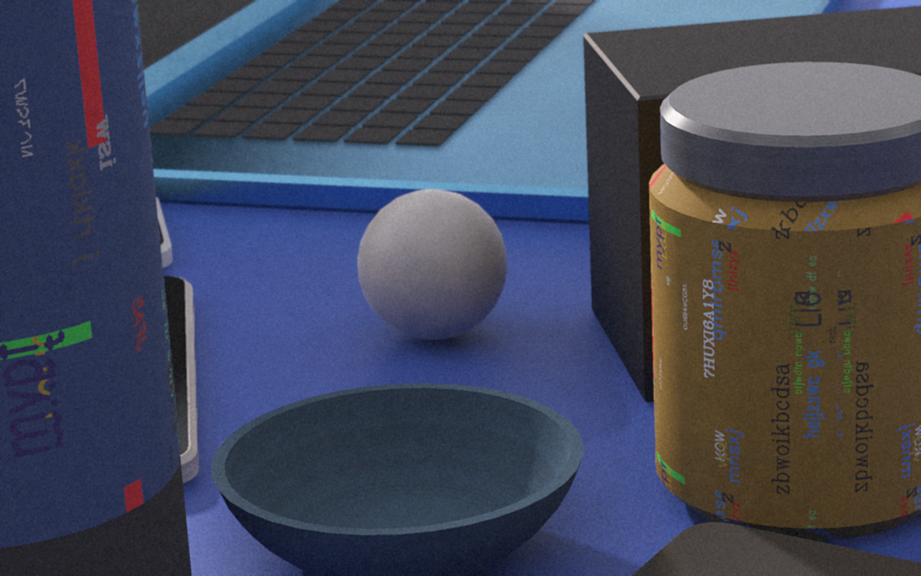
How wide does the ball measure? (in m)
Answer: 0.042 m
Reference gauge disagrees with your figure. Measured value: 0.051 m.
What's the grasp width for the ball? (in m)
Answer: 0.051 m
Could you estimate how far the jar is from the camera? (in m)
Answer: 0.638 m
